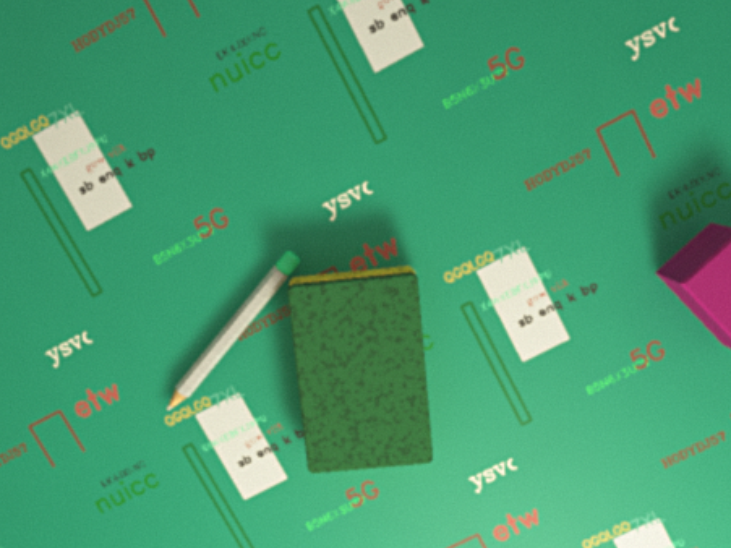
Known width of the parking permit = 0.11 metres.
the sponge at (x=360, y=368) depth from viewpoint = 0.39 metres.
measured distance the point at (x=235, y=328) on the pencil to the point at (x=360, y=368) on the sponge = 0.07 metres.
